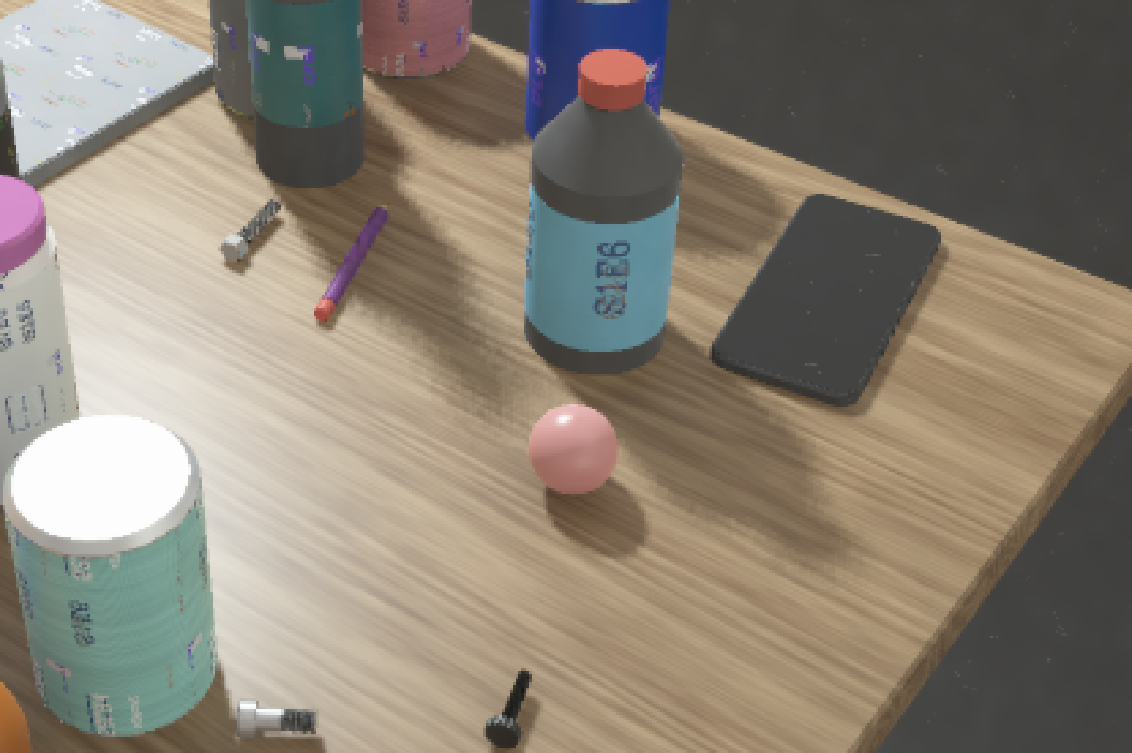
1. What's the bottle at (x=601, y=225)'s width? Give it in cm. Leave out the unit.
6.6
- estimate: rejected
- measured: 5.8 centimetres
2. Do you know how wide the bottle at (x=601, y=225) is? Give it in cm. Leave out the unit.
5.8
